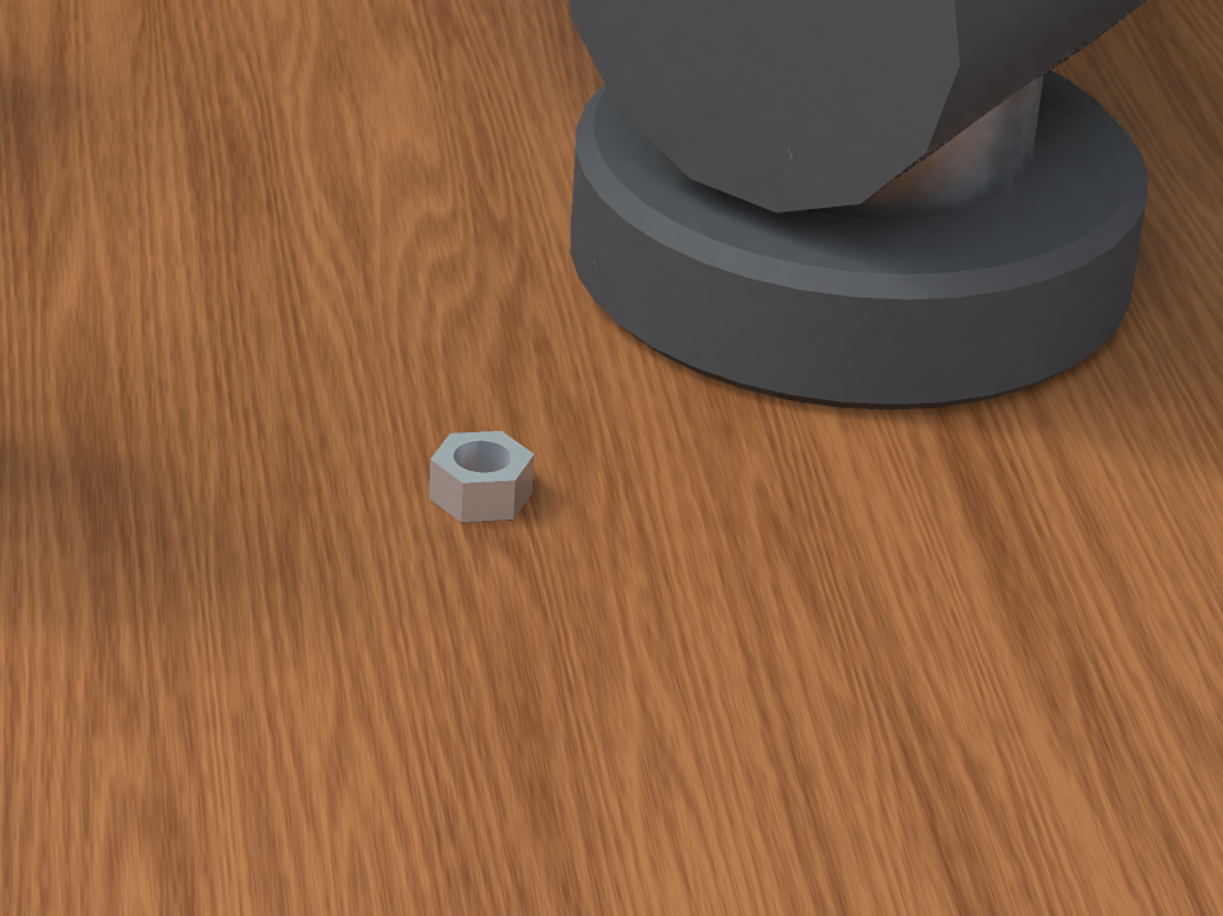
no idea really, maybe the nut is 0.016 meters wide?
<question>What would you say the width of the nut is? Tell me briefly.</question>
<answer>0.021 meters, roughly.</answer>
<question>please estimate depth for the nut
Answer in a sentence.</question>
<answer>I'd estimate 0.742 meters.</answer>
